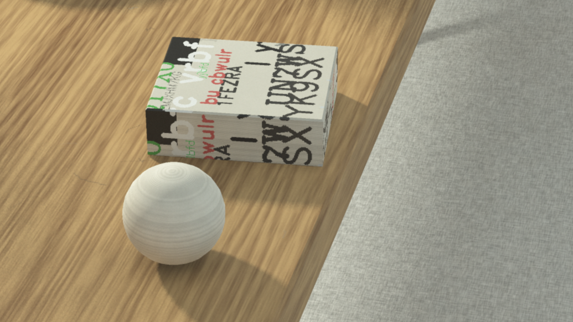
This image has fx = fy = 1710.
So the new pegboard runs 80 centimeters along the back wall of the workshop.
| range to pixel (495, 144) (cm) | 234.4 |
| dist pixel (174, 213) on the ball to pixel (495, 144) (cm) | 169 |
